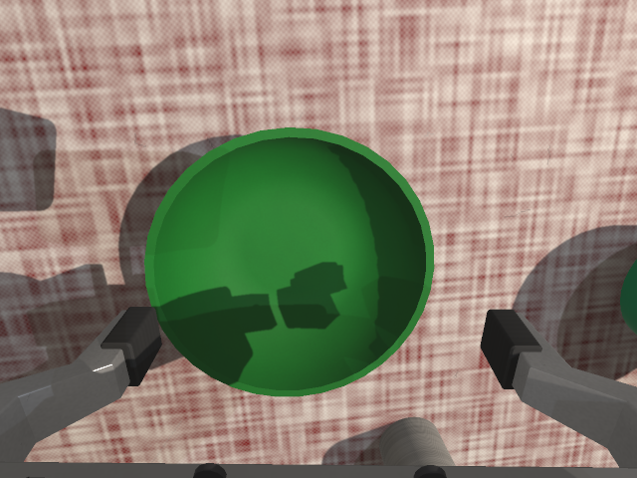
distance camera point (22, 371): 7 inches
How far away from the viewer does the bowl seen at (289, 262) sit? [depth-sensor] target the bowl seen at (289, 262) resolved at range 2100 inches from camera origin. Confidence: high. Roughly 6.8 inches. The 2100 inches figure must have the wrong number or unit.
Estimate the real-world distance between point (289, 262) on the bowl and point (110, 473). 4.3 inches
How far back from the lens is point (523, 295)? 7.6 inches
